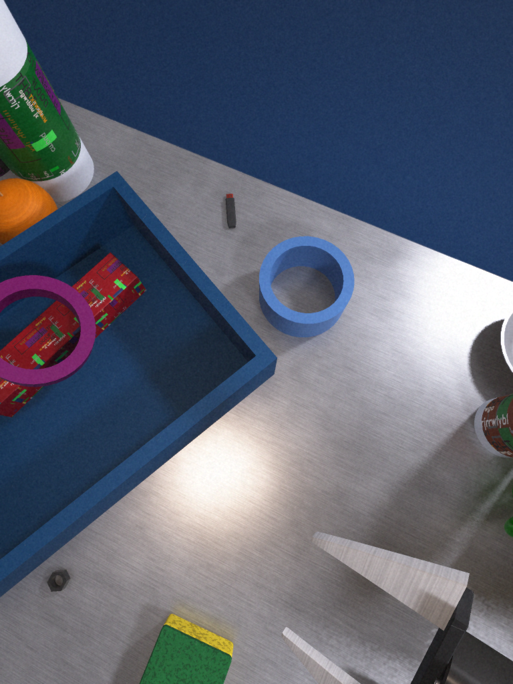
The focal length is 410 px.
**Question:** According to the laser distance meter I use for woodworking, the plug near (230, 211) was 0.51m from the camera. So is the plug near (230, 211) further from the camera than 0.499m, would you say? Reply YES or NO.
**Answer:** YES

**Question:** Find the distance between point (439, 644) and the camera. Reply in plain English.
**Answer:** The depth at point (439, 644) is 0.187m.

